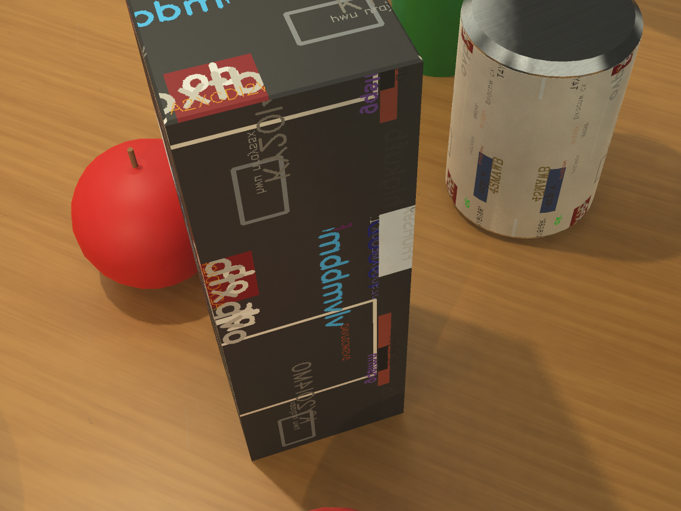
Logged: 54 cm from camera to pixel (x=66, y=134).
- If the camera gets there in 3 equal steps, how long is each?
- 18 cm
